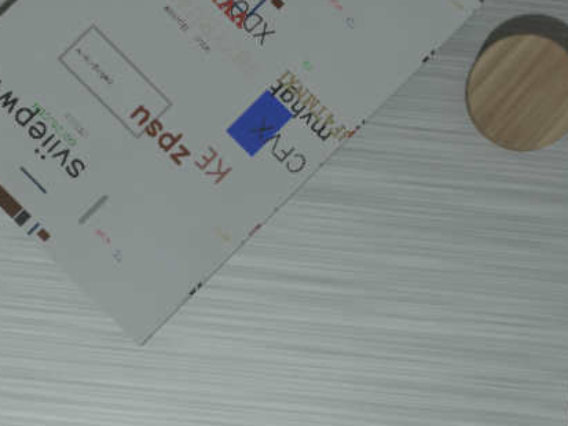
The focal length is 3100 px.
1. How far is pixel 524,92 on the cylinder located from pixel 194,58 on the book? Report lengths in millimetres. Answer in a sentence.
That's roughly 124 mm.
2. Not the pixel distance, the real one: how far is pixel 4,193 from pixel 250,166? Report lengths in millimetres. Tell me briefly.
Close to 92 mm.
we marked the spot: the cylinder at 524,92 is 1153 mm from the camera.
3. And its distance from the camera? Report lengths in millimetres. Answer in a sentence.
It's 1153 mm away.
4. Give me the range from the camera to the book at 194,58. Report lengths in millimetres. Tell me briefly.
Depth: 1157 mm.
